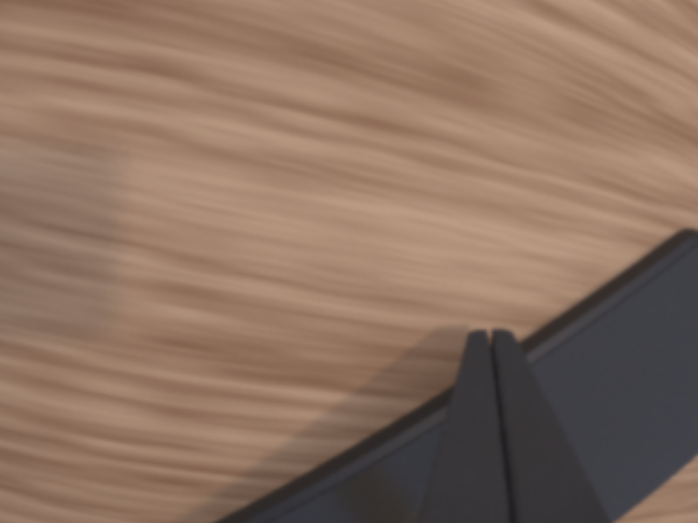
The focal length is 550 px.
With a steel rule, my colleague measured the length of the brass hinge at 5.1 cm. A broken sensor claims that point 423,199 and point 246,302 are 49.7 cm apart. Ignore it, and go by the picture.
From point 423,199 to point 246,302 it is 3.8 cm.
